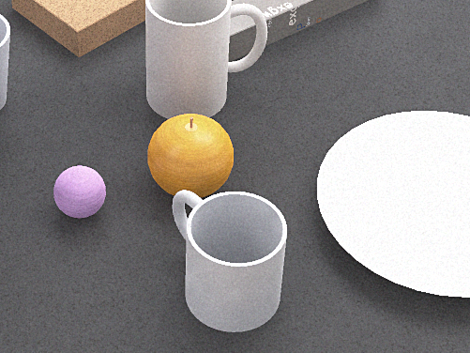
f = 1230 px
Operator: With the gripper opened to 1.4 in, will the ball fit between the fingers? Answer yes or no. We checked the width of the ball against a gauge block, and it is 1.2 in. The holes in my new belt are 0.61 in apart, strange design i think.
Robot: yes
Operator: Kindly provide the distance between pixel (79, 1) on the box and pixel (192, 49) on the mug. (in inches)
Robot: 5.1
